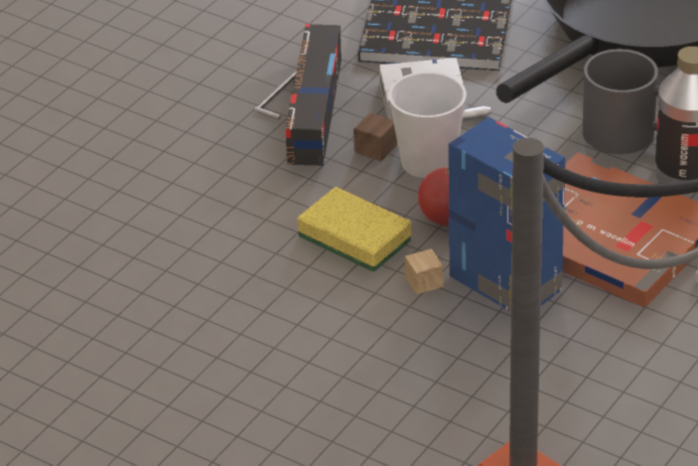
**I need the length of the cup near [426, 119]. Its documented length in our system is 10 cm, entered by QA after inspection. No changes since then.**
It's 10 cm long.

